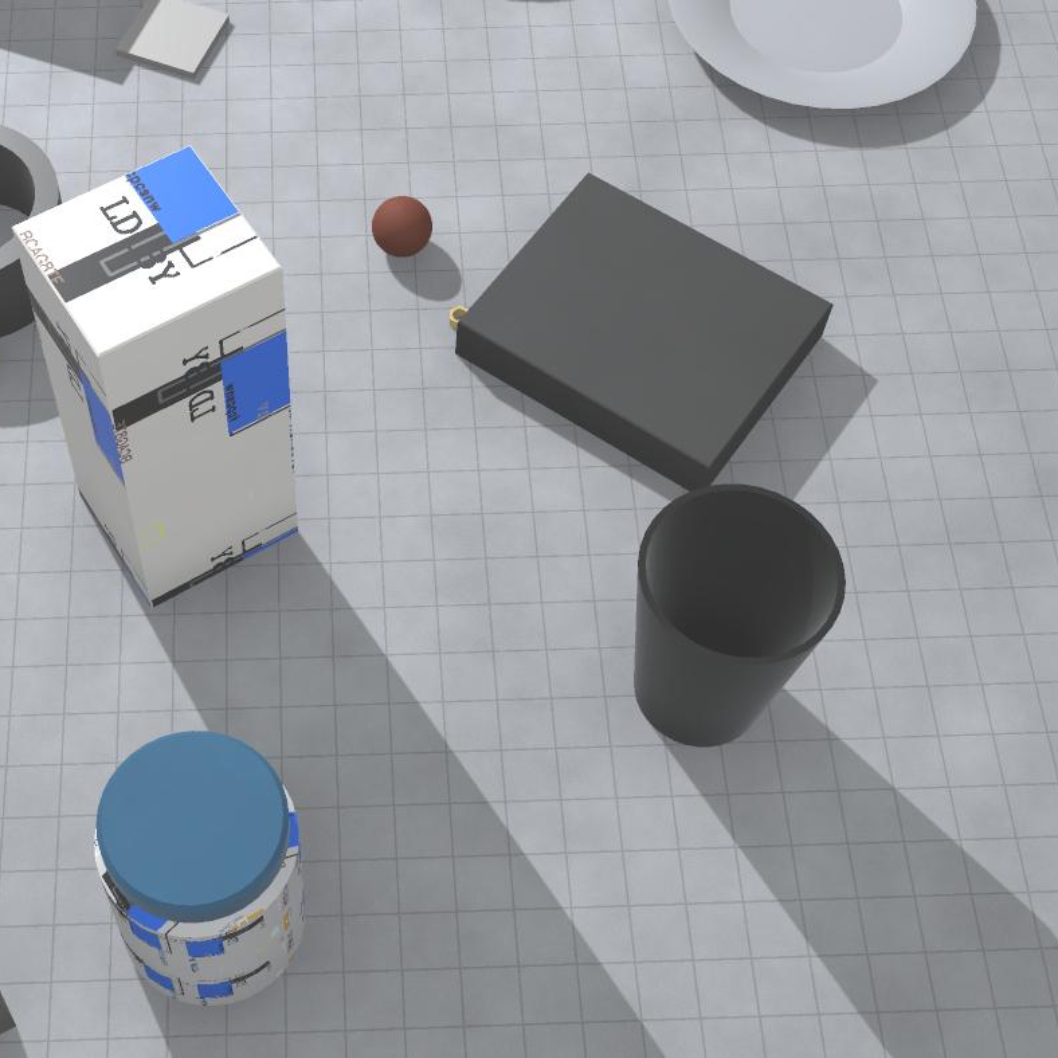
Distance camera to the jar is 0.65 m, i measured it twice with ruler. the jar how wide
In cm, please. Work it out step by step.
Distance from the camera = 65.0 cm (given)
Opposite edges: (109, 899), (299, 836)
Size in the image = √((299 - 109)² + (899 - 836)²) = 200 px
Focal length ≈ 1840 px
Actual size = distance from the camera · size in the image / focal length = 65.0 · 200 / 1840 = 7.1 cm
